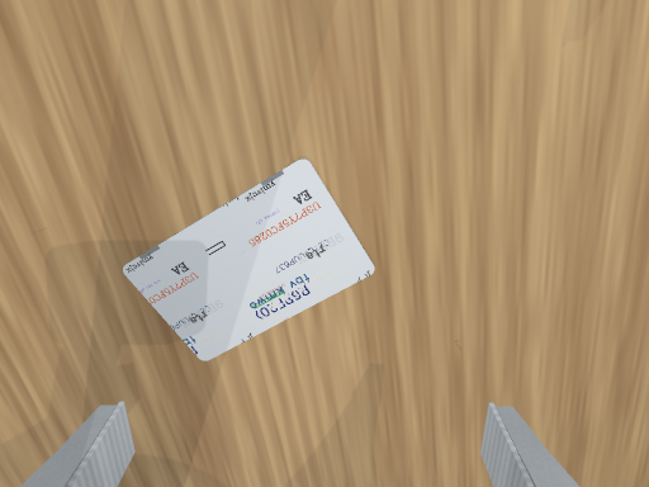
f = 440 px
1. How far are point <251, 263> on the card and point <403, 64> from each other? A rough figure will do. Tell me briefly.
Close to 9 cm.
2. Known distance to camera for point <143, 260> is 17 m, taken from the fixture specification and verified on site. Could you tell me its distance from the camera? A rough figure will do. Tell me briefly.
17 m can't be right. It looks like about 17 cm.
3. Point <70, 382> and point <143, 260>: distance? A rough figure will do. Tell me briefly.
I'd say 7 cm.
